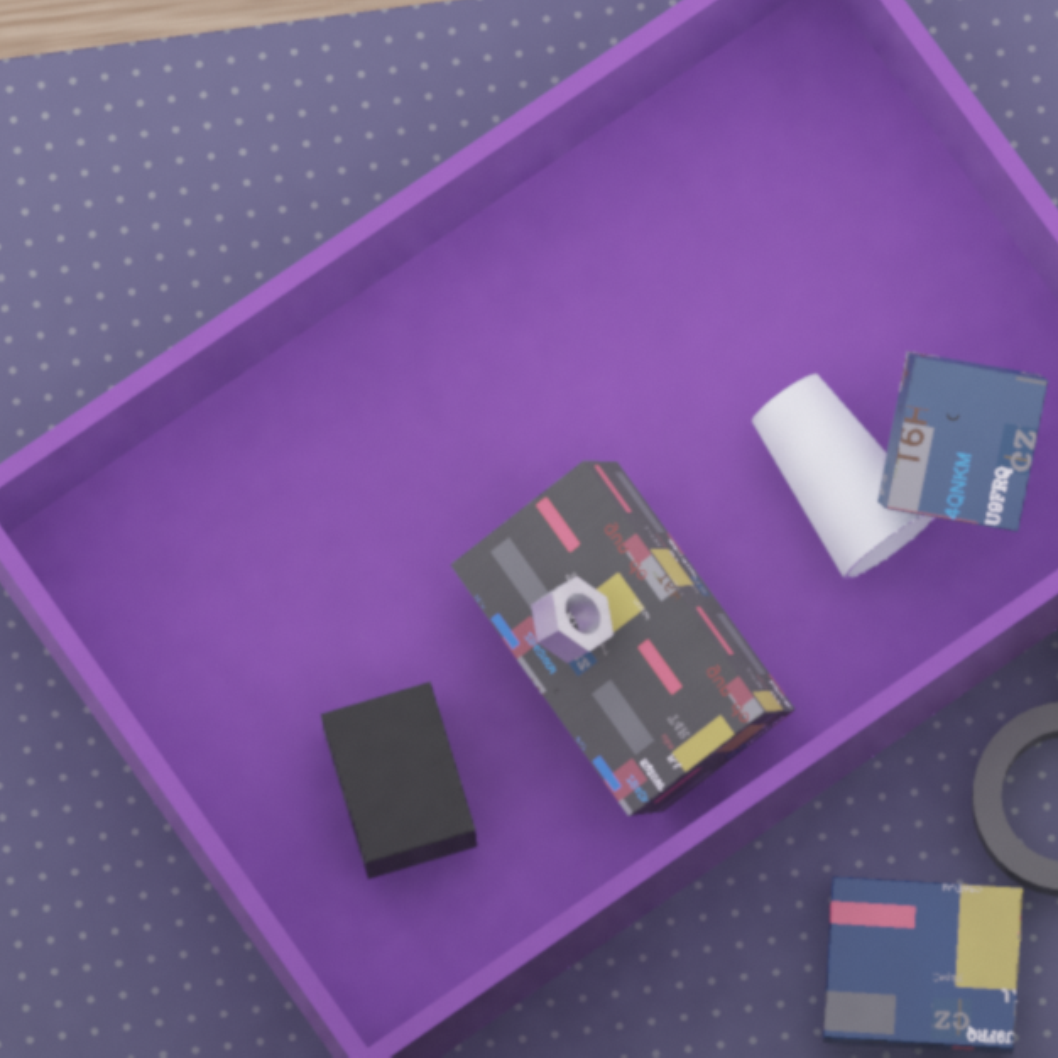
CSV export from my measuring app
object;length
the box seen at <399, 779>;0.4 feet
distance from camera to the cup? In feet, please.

Roughly 22.8 feet.

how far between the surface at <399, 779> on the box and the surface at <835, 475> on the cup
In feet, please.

Roughly 1.3 feet.

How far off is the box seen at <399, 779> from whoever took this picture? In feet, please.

Roughly 22.6 feet.

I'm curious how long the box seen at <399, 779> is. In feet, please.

0.4 feet.

